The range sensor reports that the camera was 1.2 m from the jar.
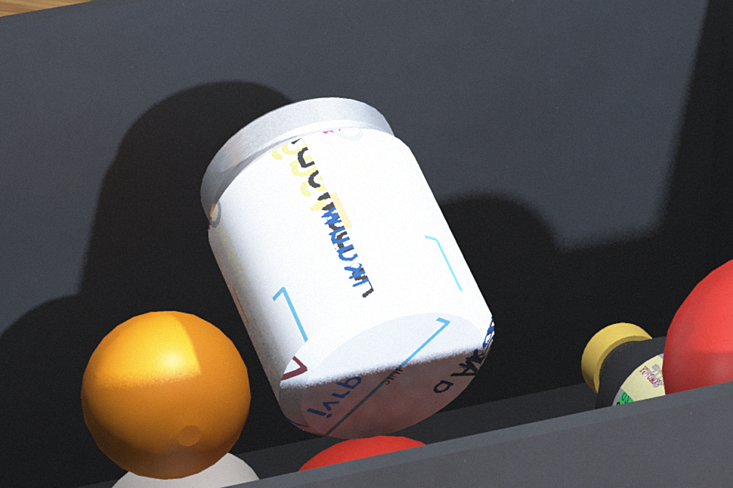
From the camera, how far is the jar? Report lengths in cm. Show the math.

Distance = 120.0 cm (given)
No estimate is needed, so the answer is 120.0 cm.
